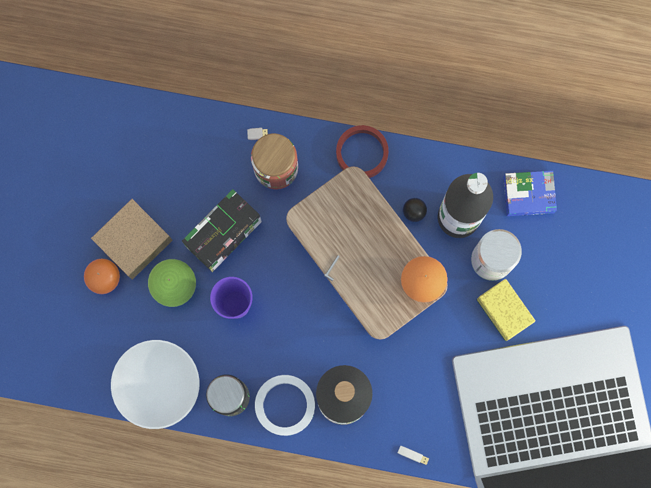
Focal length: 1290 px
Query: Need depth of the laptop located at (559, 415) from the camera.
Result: Roughly 2.22 m.
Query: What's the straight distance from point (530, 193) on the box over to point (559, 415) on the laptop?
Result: Roughly 0.39 m.
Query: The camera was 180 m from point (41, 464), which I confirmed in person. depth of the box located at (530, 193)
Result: Roughly 2.26 m.
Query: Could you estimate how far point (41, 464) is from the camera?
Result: Roughly 3.1 m. The 180 m figure must have the wrong number or unit.
